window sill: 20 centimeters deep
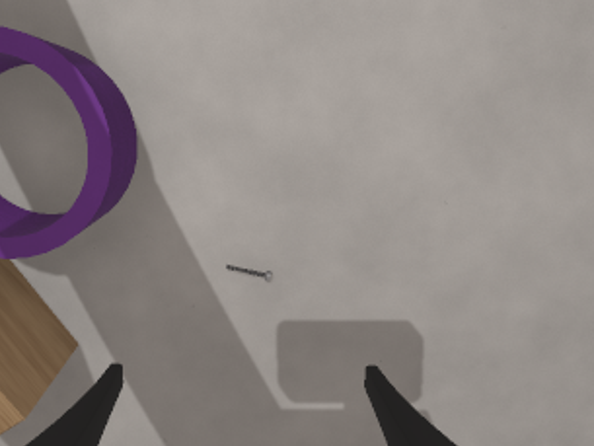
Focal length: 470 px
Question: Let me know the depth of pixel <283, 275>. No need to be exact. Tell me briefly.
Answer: The camera is 26 centimeters from pixel <283, 275>.

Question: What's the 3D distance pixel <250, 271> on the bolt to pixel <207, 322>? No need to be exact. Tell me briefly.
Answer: About 4 centimeters apart.

